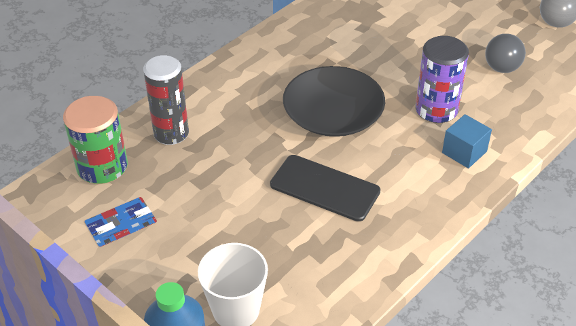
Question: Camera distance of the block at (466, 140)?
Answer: 126.4 cm

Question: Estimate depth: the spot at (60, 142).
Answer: 265.6 cm

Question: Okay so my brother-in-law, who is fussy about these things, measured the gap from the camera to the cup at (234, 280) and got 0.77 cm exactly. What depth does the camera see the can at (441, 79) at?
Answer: 129 cm

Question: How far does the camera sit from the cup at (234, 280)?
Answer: 0.77 cm can't be right. It looks like about 112.7 cm.

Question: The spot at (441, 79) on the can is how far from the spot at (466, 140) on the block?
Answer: 9.9 cm

